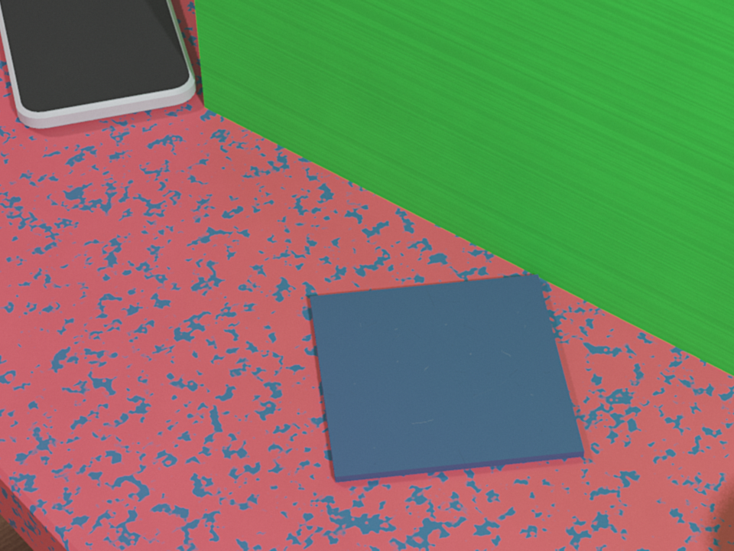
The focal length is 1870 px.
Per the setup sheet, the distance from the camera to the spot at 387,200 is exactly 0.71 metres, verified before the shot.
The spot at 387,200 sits 0.71 metres from the camera.
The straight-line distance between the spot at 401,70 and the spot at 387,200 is 0.07 metres.
